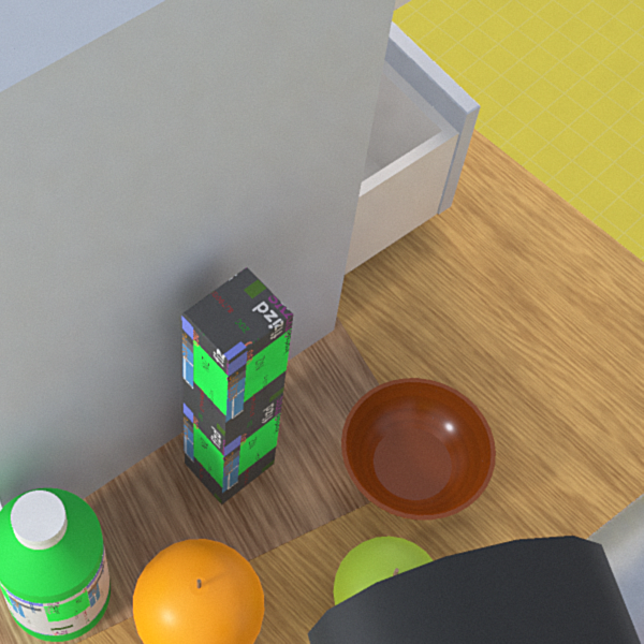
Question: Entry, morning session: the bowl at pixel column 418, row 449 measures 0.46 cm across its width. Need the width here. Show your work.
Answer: 0.46 cm can't be right, so I'll go by the picture.
Distance ≈ 89.4 cm
Endpoints: (341, 449), (495, 449)
Apparent span = 495 − 341 = 154 px
Focal length ≈ 1370 px
True span = distance × apparent span / focal length = 89.4 × 154 / 1370 = 10.0 cm
